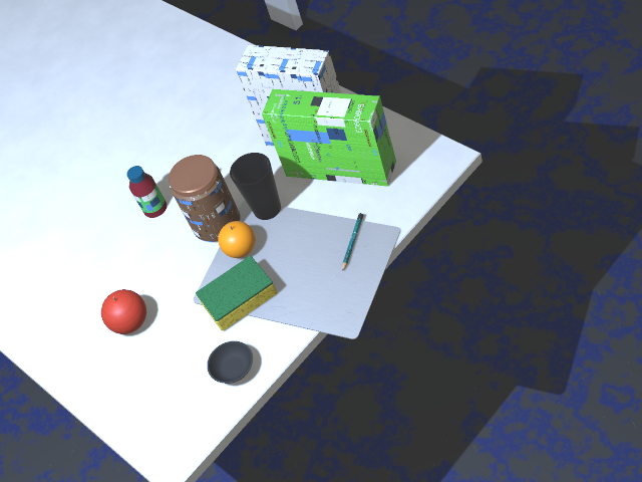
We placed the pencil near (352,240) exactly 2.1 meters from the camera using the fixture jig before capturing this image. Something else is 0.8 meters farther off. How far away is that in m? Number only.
2.9
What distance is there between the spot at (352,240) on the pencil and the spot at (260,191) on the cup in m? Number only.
0.22
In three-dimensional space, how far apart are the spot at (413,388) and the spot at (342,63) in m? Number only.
1.33
